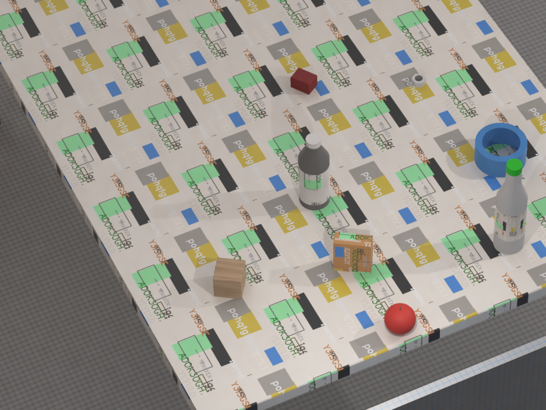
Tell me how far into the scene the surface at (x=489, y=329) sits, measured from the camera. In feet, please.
18 ft.

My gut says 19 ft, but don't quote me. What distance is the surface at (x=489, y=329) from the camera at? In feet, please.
18 ft.

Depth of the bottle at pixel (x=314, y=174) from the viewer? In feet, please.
15.6 ft.

